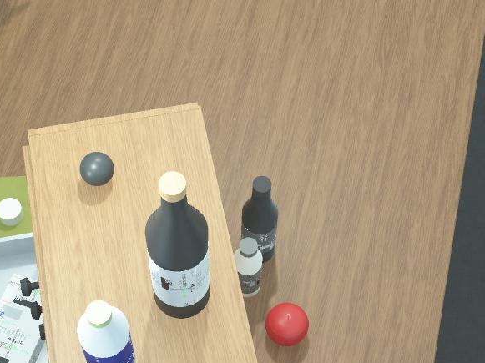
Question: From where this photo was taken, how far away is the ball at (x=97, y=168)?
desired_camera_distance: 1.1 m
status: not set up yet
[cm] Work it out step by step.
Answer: Physical size ≈ 4.7 cm
Endpoints: (84, 157), (108, 180)
Size in pixels = √((108 - 84)² + (180 - 157)²) = 33 px
Focal length ≈ 1040 px
Distance = focal length · physical size / size in pixels = 1040 · 4.7 / 33 = 148.1 cm
